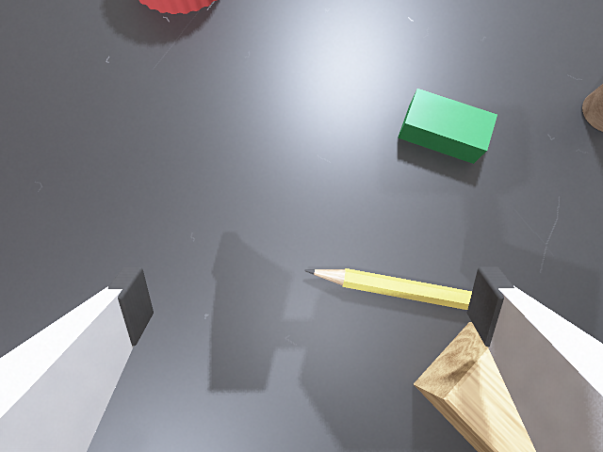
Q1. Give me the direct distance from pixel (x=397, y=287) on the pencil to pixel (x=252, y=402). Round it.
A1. 8cm

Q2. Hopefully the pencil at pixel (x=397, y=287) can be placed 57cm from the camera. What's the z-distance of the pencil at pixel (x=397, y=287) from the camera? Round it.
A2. 16cm

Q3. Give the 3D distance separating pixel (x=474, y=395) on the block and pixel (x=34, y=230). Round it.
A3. 19cm

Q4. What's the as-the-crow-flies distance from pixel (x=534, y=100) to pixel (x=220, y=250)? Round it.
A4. 18cm

